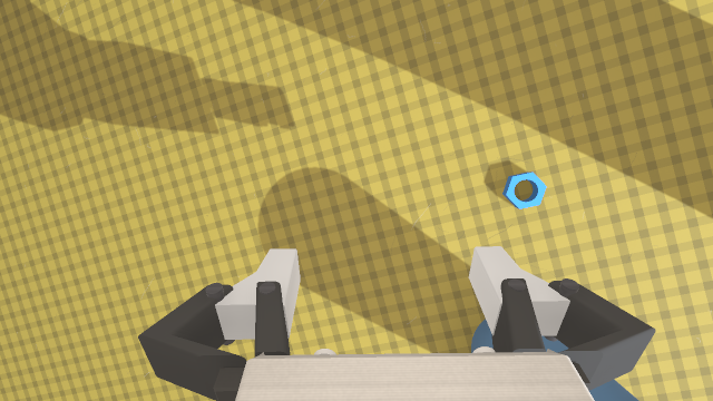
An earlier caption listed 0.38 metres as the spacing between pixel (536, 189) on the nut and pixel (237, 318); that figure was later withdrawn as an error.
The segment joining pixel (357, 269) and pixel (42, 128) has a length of 0.27 metres.
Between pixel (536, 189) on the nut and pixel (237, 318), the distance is 0.18 metres.
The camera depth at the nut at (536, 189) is 0.21 metres.
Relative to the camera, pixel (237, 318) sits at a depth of 0.1 metres.
